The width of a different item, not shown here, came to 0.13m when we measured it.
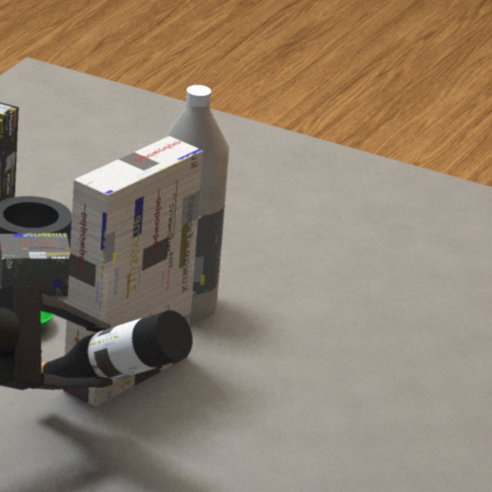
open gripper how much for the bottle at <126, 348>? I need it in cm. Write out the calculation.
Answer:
Depth ~ 340.7 cm
Endpoints: (109, 328), (124, 376)
Apparent size = sqrt((124 - 109)**2 + (376 - 328)**2) = 50 px
Focal length ~ 2900 px
Physical size = depth * apparent size / focal length = 340.7 * 50 / 2900 = 5.9 cm
